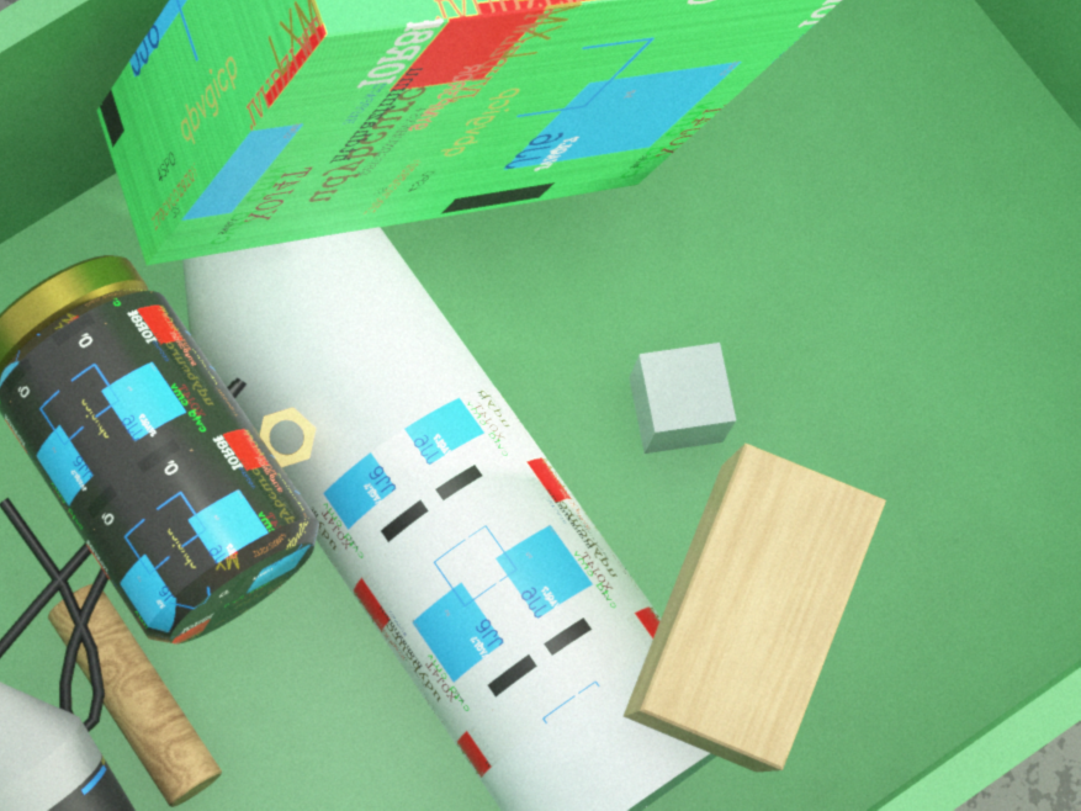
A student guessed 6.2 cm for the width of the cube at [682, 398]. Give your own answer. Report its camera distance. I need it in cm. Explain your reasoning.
Real size ≈ 3.6 cm
Opposite edges: (635, 405), (729, 391)
Size in pixels = √((729 - 635)² + (405 - 391)²) = 95 px
Focal length ≈ 2660 px
Depth = focal length × real size / size in pixels = 2660 × 3.6 / 95 = 100.8 cm
